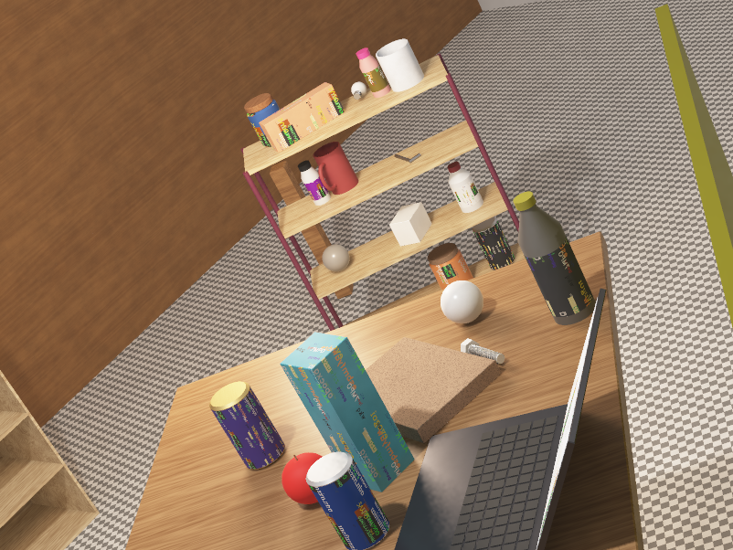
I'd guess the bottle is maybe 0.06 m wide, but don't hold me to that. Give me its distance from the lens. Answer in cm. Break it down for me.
Physical span ≈ 6.5 cm
Opposite edges: (529, 267), (571, 248)
Apparent span = √((571 - 529)² + (267 - 248)²) = 46 px
Focal length ≈ 1570 px
Depth = focal length · physical span / apparent span = 1570 · 6.5 / 46 = 221.8 cm
